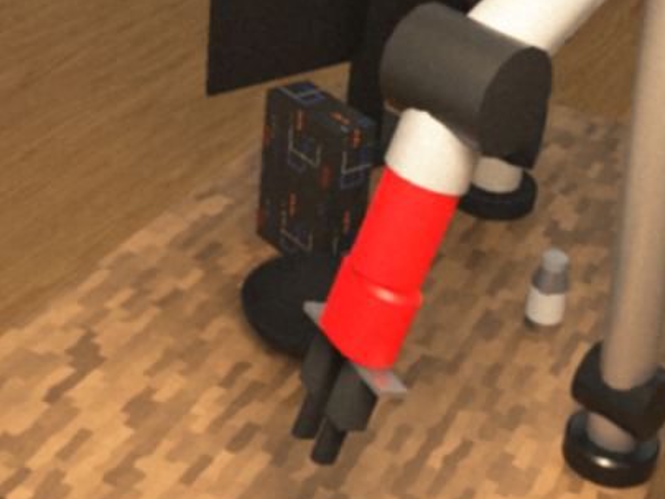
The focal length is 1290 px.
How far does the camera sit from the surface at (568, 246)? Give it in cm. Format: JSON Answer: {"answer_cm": 175}
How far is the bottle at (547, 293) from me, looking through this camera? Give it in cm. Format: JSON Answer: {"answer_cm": 153}
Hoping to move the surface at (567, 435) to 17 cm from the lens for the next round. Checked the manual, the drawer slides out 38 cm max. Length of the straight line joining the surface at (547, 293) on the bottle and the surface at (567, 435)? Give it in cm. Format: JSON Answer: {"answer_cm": 23}
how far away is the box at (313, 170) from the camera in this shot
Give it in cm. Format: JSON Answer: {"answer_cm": 156}
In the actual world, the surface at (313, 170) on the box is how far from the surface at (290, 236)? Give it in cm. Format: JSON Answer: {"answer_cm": 12}
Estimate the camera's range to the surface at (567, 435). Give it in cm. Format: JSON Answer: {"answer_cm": 136}
